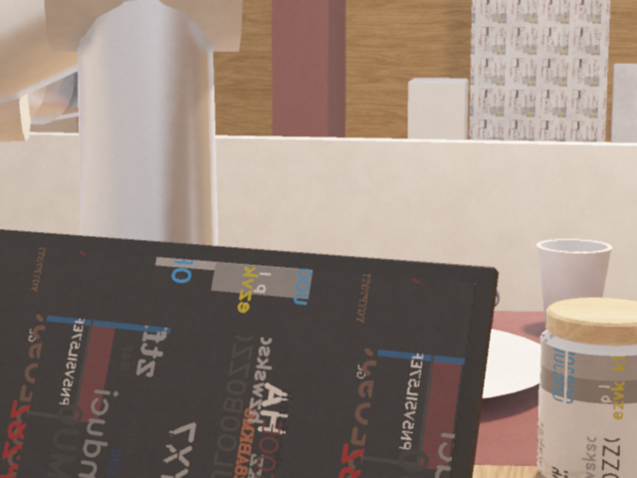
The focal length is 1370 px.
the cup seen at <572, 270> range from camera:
1287 millimeters.
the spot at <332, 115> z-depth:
3668 millimeters.
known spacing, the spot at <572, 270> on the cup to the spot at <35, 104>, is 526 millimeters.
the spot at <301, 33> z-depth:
3563 millimeters.
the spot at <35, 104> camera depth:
1076 millimeters.
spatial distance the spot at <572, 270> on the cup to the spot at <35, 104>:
526 millimeters.
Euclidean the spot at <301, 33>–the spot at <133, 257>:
2892 millimeters.
